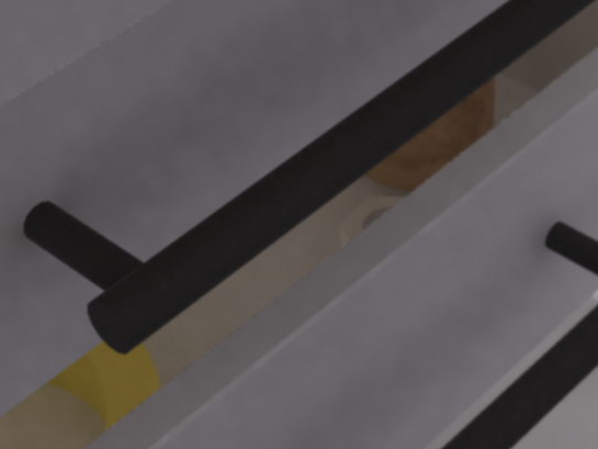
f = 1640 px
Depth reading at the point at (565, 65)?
51.7 cm
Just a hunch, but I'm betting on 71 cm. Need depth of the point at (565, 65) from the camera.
51.7 cm
